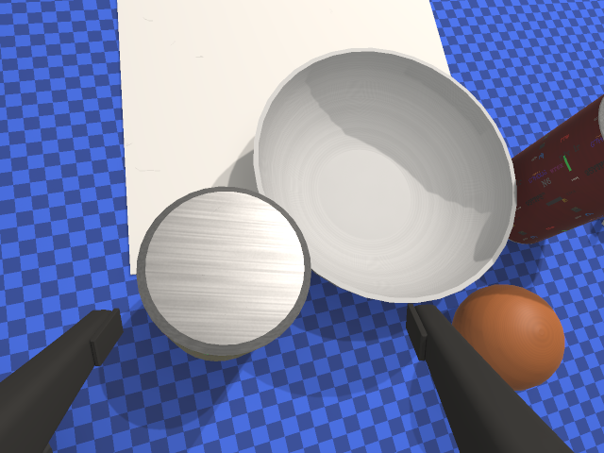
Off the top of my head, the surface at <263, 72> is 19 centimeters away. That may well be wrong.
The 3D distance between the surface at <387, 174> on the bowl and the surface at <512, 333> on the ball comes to 14.3 centimeters.
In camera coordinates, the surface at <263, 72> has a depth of 35 centimeters.
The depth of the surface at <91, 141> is 30.7 centimeters.
